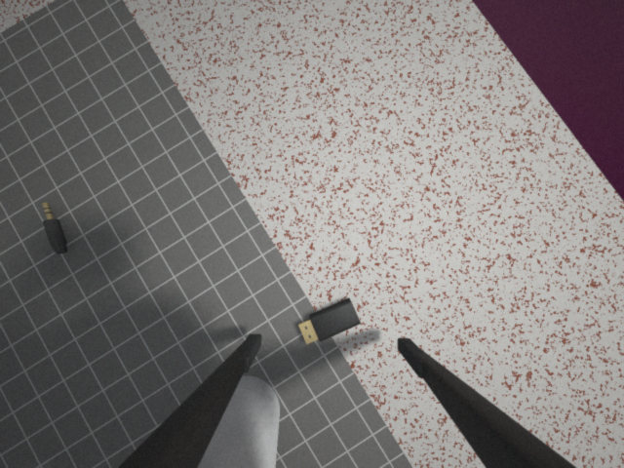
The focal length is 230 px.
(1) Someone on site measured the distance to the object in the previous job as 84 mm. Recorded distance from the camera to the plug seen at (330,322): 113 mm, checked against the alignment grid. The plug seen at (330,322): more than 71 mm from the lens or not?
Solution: yes
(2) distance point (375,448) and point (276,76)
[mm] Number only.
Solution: 204
